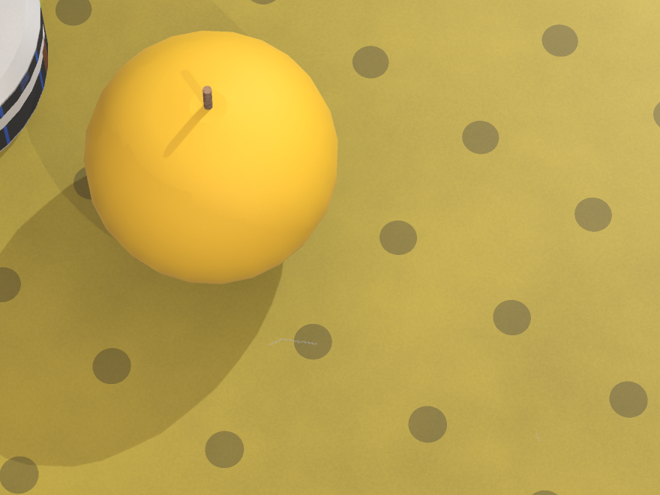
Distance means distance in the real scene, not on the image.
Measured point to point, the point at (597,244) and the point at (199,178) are 5 inches apart.
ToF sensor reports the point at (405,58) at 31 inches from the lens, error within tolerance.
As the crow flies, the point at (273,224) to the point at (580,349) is 4 inches.
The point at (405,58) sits 31 inches from the camera.
